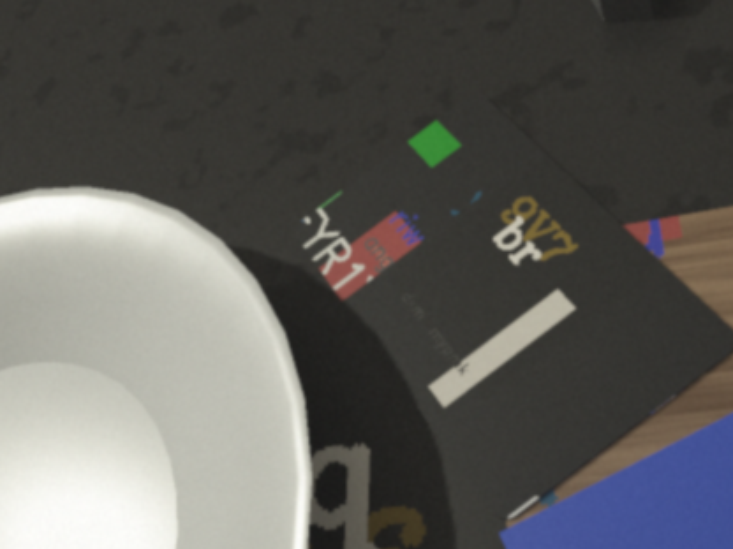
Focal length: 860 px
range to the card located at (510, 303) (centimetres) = 16.9
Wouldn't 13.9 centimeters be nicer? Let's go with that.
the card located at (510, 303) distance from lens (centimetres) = 16.9
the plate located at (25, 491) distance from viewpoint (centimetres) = 18.7
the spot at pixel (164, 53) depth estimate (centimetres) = 25.3
